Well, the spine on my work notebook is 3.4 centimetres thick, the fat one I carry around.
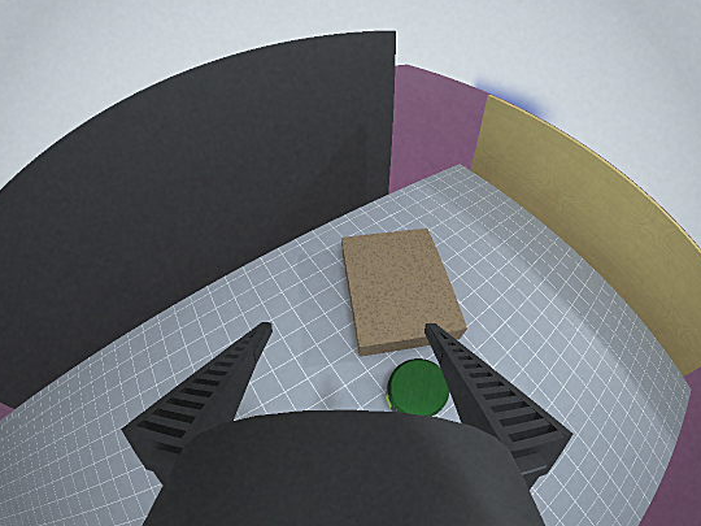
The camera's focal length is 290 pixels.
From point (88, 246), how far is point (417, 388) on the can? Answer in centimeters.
80.4 centimetres

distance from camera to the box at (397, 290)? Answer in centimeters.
43.8 centimetres

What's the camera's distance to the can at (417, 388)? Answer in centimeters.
34.5 centimetres

